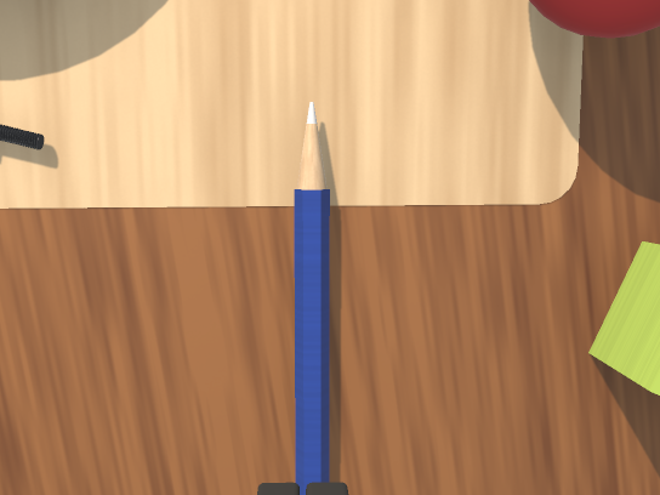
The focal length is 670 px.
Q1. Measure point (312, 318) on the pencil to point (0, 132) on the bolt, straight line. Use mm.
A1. Roughly 109 mm.

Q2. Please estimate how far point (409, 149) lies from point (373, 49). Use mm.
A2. Roughly 33 mm.

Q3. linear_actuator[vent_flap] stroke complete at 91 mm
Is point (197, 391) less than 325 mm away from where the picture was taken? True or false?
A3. True.

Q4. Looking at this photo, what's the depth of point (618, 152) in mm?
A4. Roughly 214 mm.

